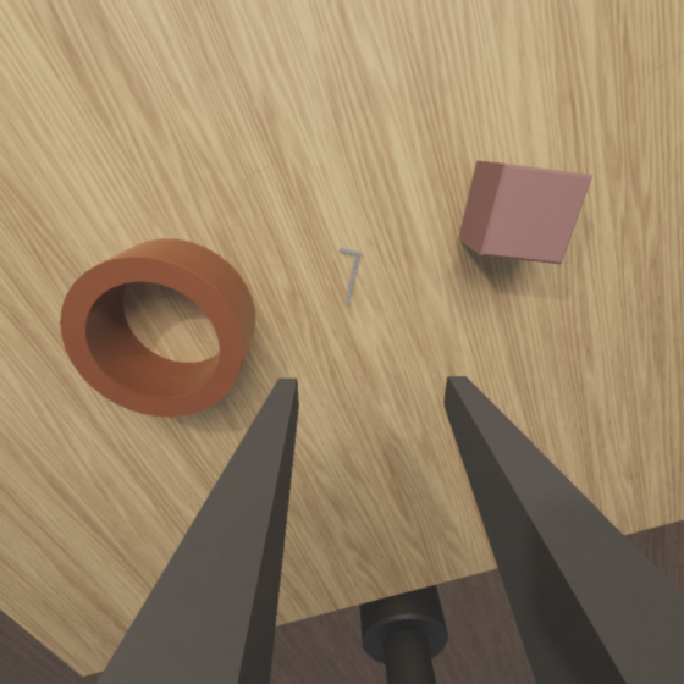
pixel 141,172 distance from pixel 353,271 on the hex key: 6in.
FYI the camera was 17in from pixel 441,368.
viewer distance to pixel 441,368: 17in.
